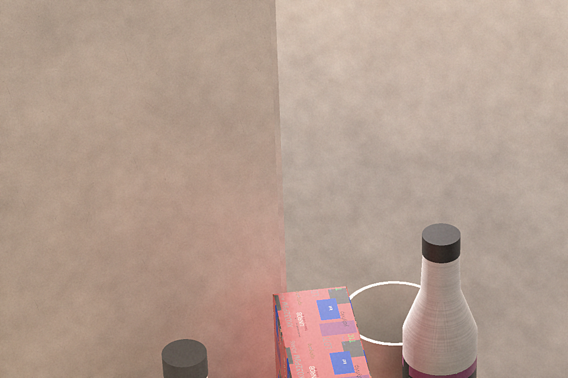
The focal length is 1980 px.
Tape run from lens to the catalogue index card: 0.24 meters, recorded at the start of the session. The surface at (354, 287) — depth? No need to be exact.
approx. 2.1 meters

